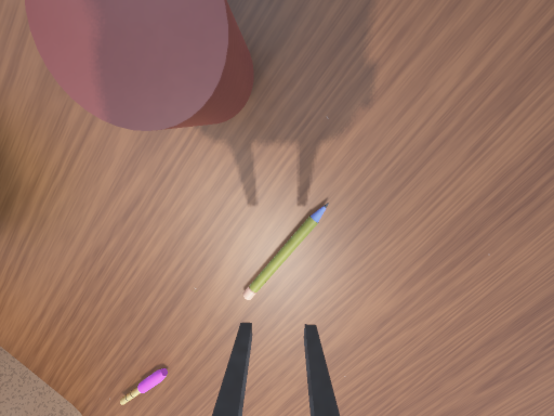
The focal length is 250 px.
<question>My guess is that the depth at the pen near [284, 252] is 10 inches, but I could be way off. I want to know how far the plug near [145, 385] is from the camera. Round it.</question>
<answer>9 inches.</answer>
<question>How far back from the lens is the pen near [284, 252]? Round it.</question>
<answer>7 inches.</answer>
